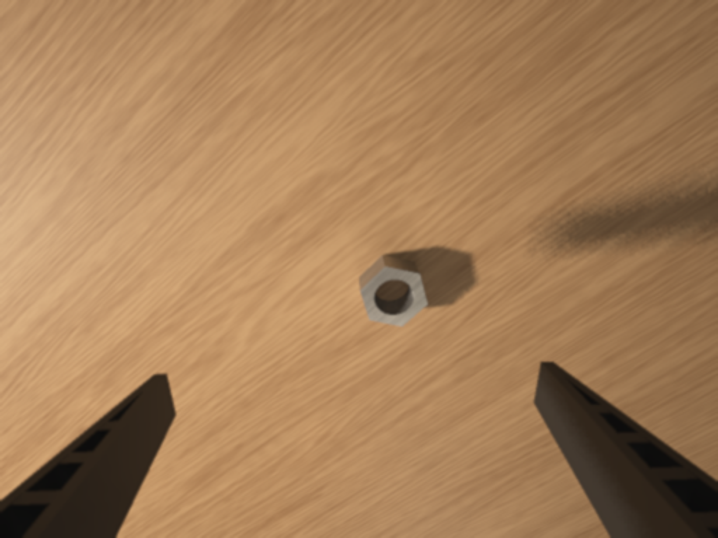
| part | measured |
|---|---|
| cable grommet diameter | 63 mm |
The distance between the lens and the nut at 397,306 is 180 mm.
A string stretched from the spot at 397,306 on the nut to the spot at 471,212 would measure 51 mm.
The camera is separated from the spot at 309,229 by 171 mm.
